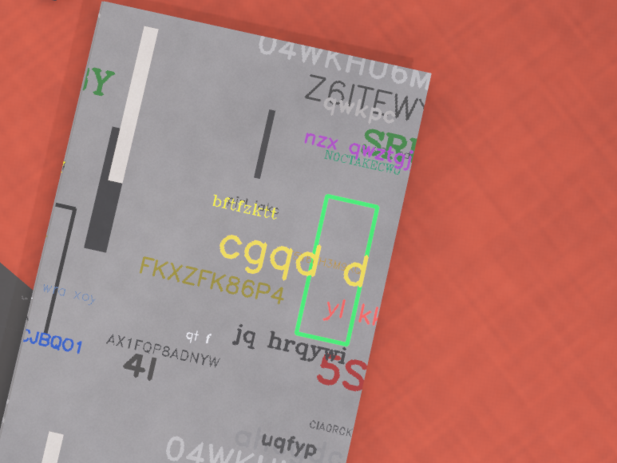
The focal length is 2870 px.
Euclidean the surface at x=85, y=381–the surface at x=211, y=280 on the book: 7cm
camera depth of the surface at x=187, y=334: 122cm
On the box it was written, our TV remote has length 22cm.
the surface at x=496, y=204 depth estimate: 125cm
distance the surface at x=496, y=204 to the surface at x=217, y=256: 13cm
